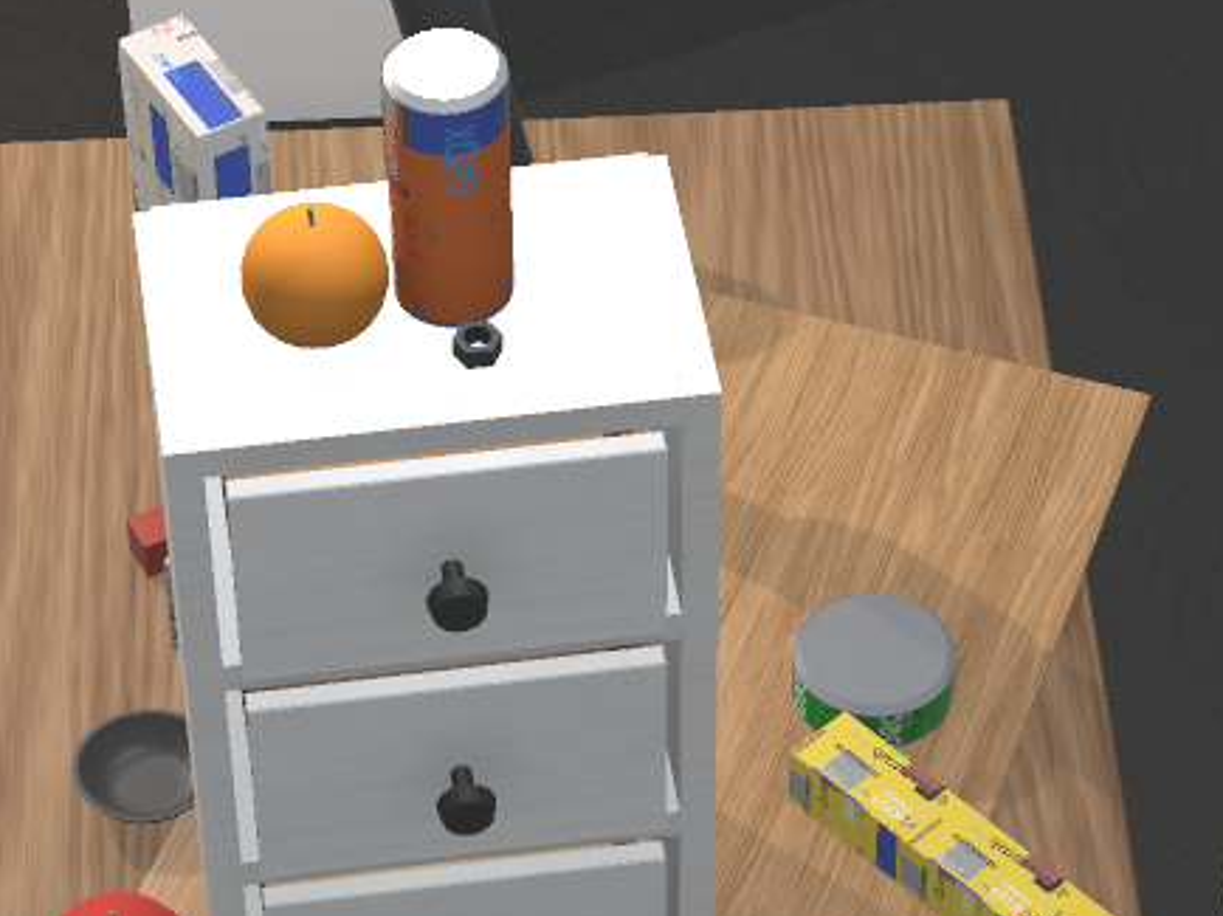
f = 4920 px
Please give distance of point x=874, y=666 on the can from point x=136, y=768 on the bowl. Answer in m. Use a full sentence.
As the crow flies, point x=874, y=666 on the can to point x=136, y=768 on the bowl is 0.39 meters.
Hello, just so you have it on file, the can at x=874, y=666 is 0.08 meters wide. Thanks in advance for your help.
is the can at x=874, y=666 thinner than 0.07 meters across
no
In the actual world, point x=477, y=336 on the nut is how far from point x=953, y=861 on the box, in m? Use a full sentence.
In the real scene, point x=477, y=336 on the nut and point x=953, y=861 on the box are separated by 0.45 meters, point to point.
